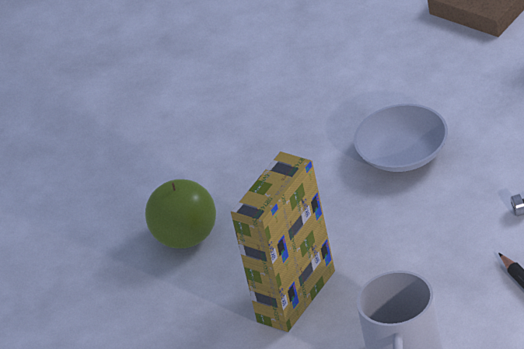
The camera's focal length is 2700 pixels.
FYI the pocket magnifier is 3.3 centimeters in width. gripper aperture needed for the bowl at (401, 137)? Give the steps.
Depth ≈ 298.4 cm
Endpoints: (354, 137), (446, 137)
Size in pixels = 446 - 354 = 92 px
Physical size = depth · size in pixels / focal length = 298.4 · 92 / 2700 = 10.2 cm
